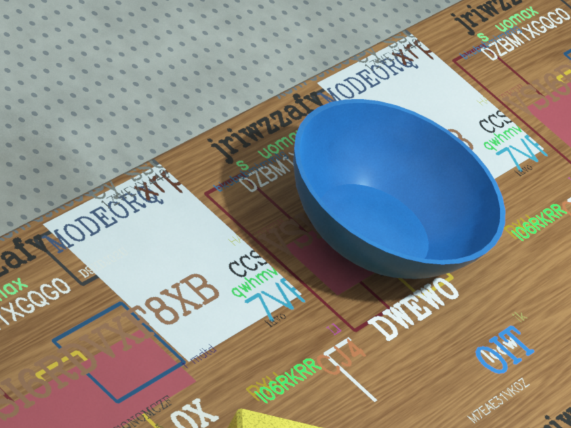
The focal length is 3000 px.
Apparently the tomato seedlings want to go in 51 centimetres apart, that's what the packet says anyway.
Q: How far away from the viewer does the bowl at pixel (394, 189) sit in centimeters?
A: ~163 centimetres
